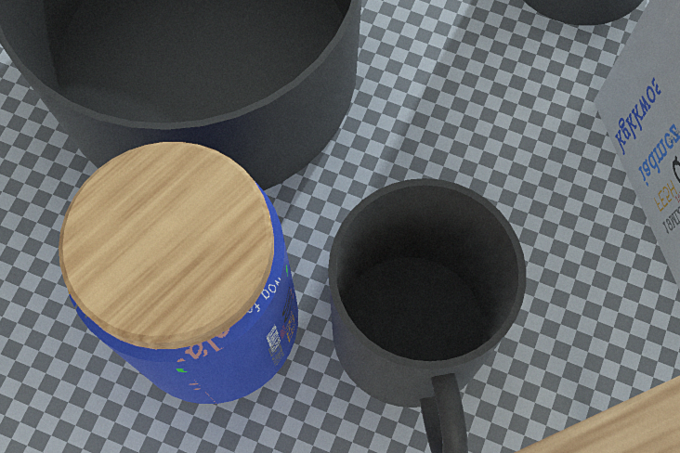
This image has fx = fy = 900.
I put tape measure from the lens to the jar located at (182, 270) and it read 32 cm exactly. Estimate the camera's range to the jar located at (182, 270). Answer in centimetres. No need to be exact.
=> The camera is 32 cm from the jar located at (182, 270).
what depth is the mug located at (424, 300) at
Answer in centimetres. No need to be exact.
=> The depth is 45 cm.
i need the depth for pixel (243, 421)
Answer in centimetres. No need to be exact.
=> 43 cm from the camera.
